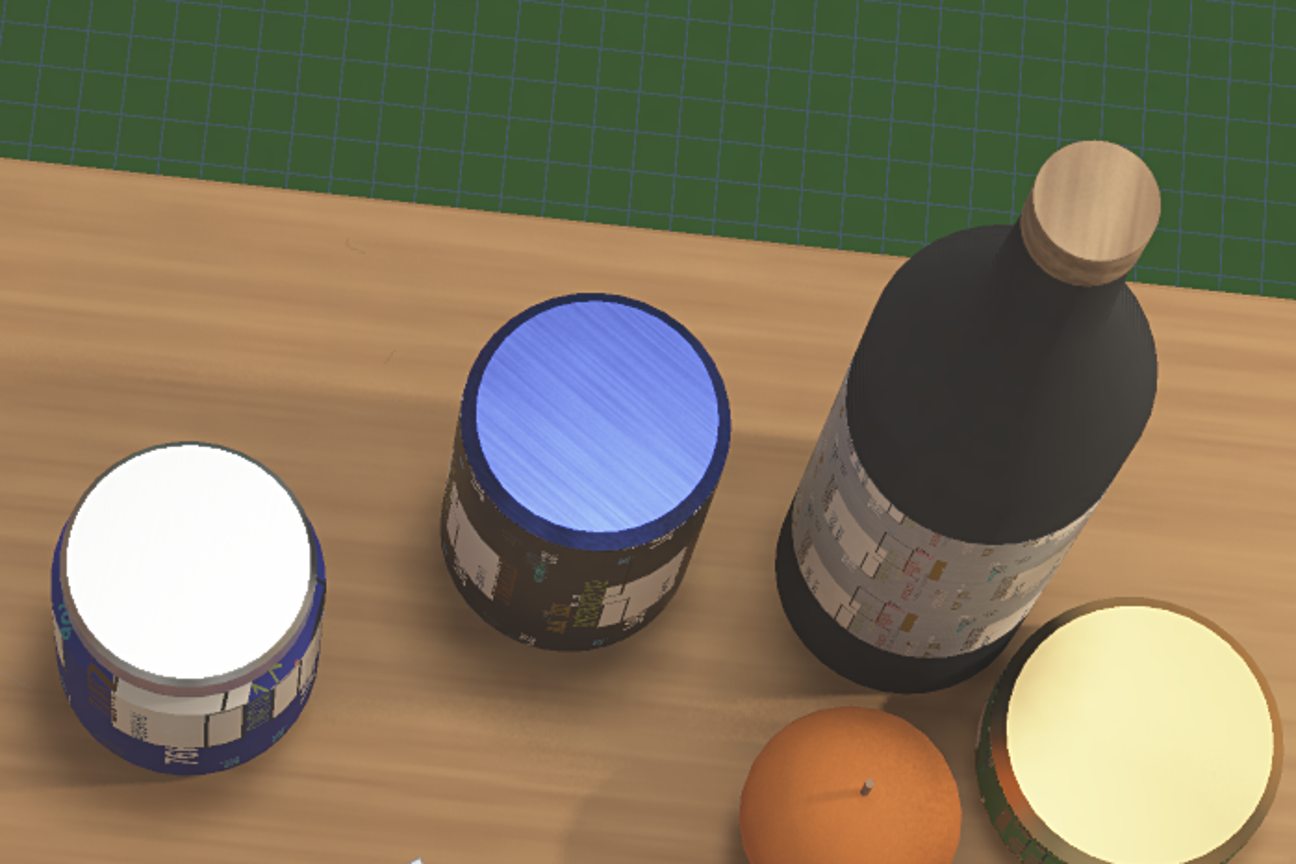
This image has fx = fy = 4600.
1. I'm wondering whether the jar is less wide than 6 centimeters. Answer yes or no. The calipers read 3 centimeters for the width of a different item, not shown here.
no
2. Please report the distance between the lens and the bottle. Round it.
115 centimeters from the camera.
